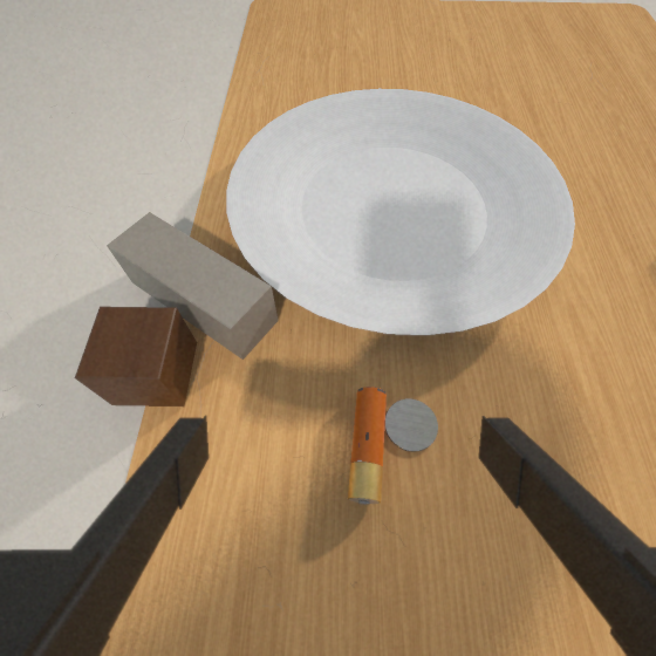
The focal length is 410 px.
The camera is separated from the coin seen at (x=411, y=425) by 0.196m.
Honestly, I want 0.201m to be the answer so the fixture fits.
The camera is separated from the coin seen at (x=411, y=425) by 0.196m.
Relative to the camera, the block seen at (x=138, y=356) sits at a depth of 0.176m.
